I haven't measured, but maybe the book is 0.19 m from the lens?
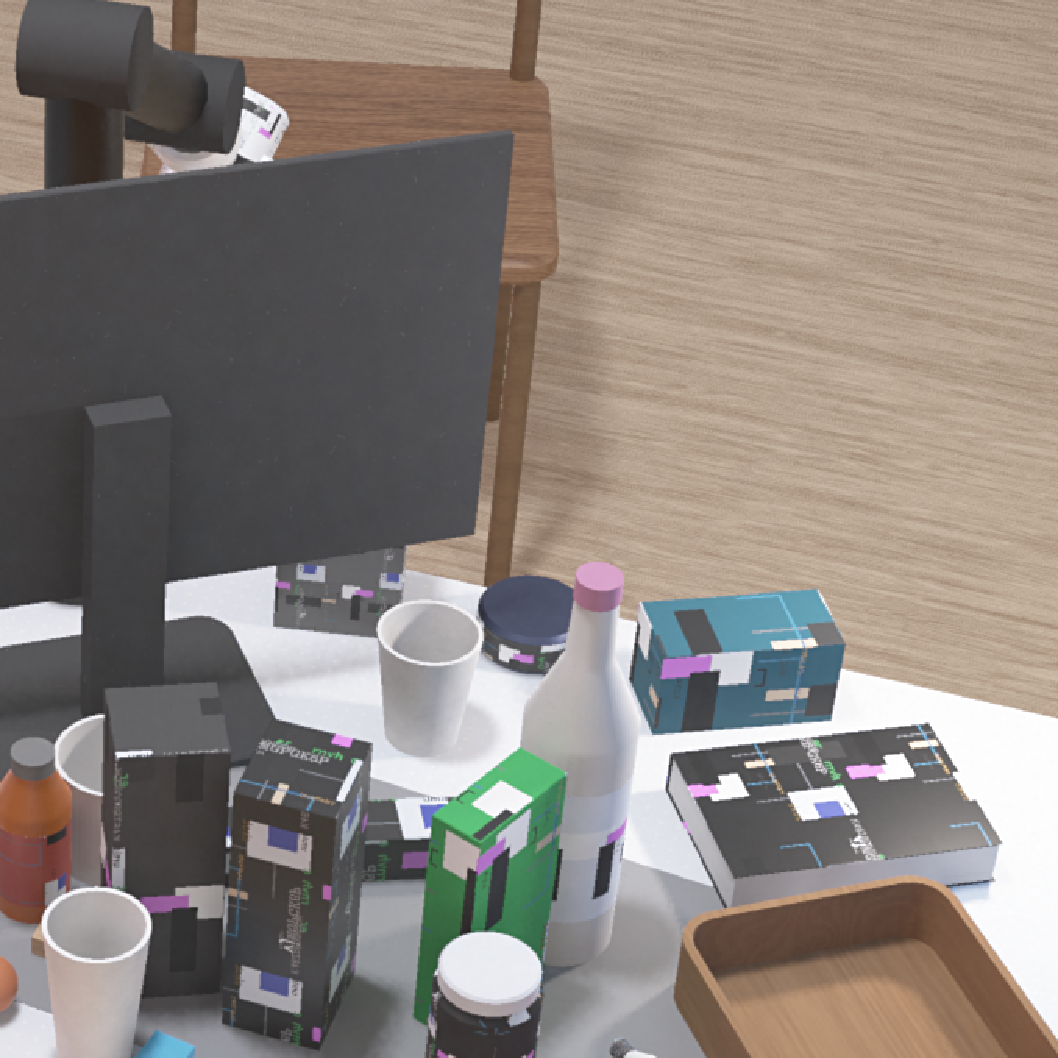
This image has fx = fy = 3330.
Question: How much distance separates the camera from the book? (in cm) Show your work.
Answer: True size: about 20.3 cm
Edge pixels: (687, 834), (976, 800)
Apparent size = sqrt((976 - 687)^2 + (834 - 800)^2) = 291 px
Distance from the camera = focal length * true size / apparent size = 3330 * 20.3 / 291 = 232.3 cm
